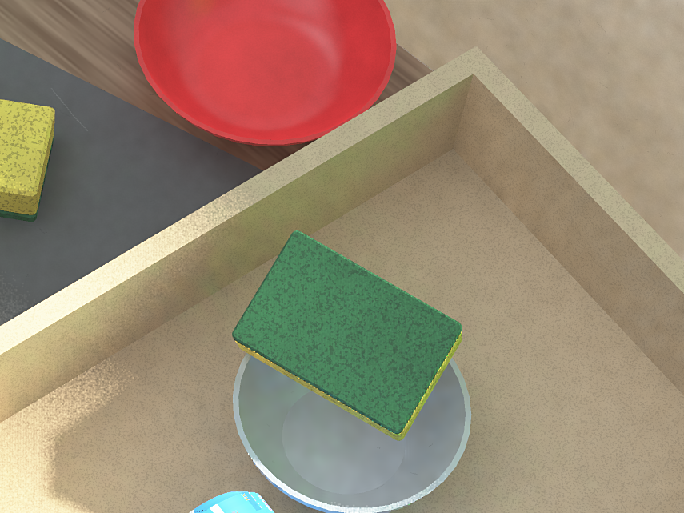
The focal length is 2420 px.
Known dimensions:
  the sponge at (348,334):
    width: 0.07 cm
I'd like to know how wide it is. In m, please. Roughly 0.07 metres. The 0.07 cm figure must have the wrong number or unit.
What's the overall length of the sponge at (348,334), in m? 0.1 metres.
